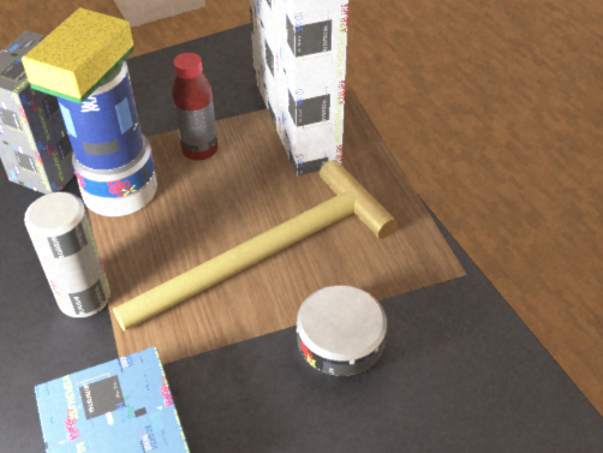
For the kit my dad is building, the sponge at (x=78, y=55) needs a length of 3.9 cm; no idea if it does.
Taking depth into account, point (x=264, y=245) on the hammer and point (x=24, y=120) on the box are 28.3 cm apart.
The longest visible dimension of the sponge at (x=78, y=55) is 10.1 cm.
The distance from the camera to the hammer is 81.2 cm.
